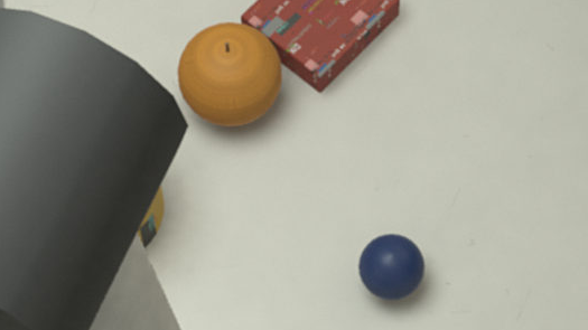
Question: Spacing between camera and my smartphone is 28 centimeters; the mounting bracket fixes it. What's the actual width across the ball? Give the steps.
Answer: Distance from the camera ~ 119.8 cm
Opposite edges: (358, 266), (423, 266)
Apparent size = 423 - 358 = 65 px
Focal length ~ 1870 px
True size = distance from the camera * apparent size / focal length = 119.8 * 65 / 1870 = 4.2 cm
